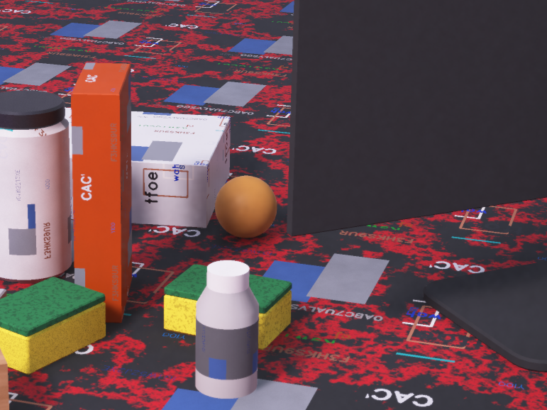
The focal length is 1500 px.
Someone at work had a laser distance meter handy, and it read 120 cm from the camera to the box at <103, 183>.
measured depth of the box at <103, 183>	120 cm.
